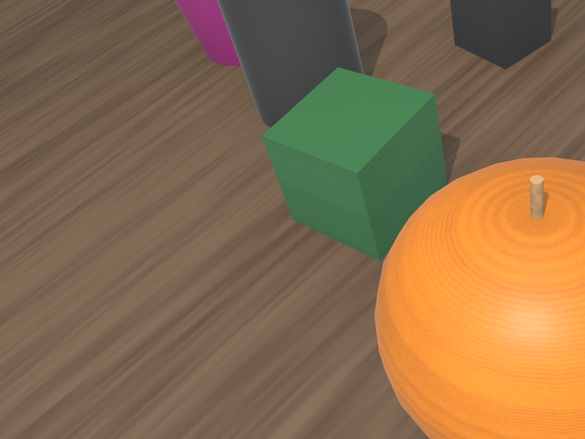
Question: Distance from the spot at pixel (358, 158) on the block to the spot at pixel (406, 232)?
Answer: 56 mm

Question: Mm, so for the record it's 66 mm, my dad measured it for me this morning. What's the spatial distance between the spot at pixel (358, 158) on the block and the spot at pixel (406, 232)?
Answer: 66 mm

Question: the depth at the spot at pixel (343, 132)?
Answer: 263 mm

